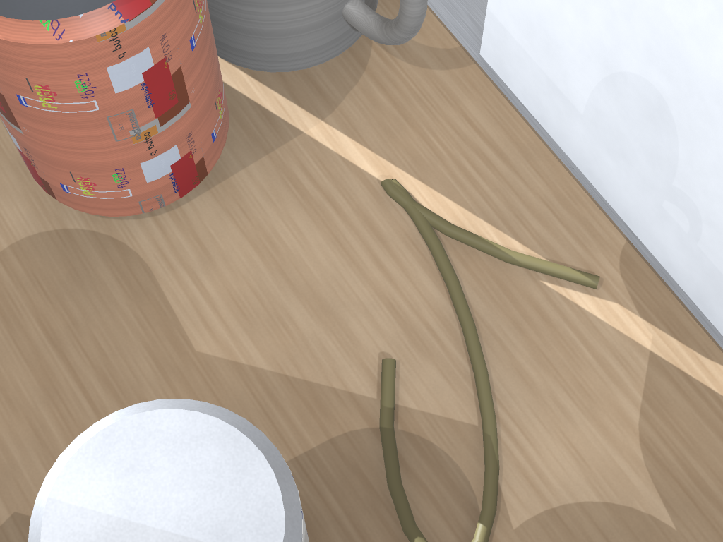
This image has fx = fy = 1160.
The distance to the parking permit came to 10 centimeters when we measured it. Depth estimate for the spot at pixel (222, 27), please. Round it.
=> 46 centimeters.
